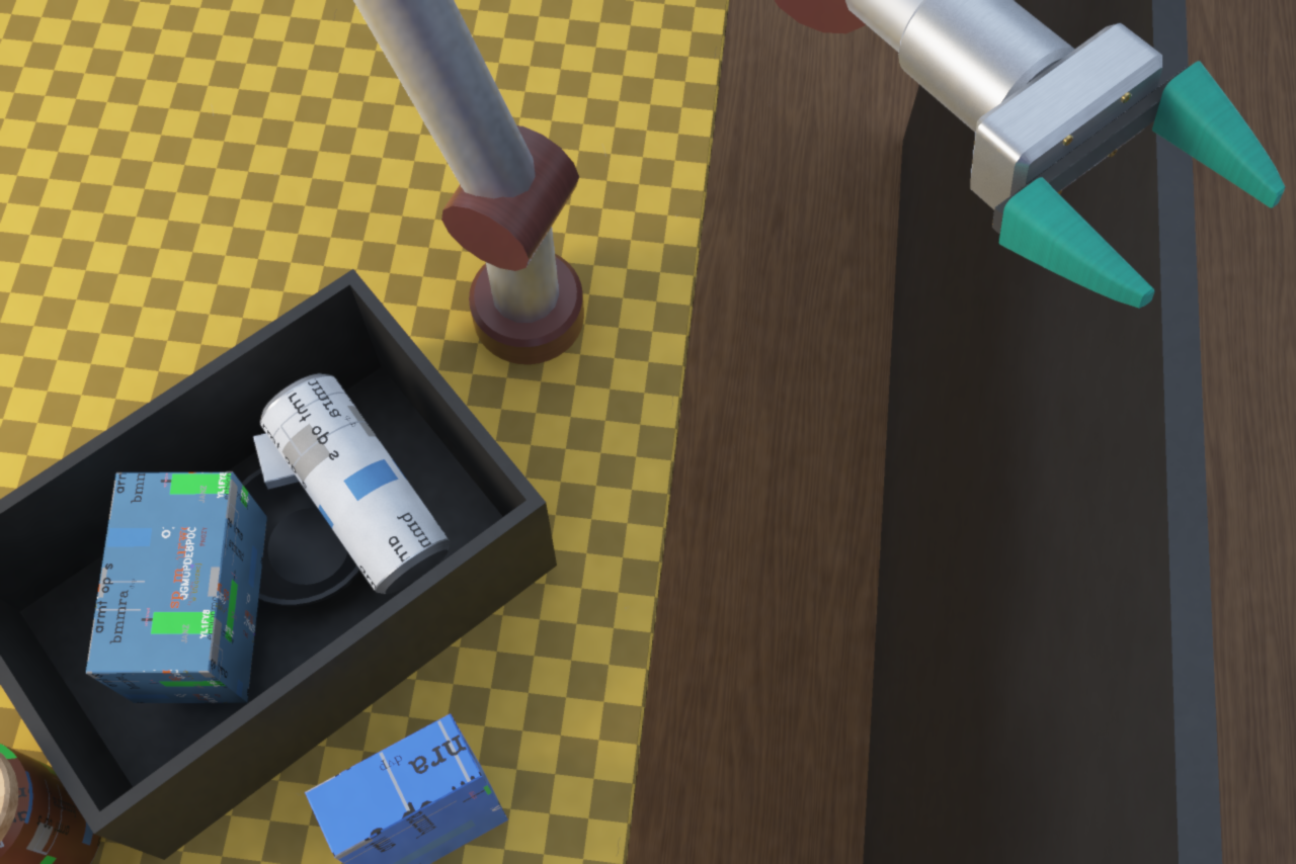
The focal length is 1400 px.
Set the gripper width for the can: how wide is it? Around 5.2 centimetres
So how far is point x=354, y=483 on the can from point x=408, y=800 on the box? Around 20.2 centimetres
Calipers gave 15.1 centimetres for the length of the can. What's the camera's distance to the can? Around 90.2 centimetres
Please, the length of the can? 15.1 centimetres
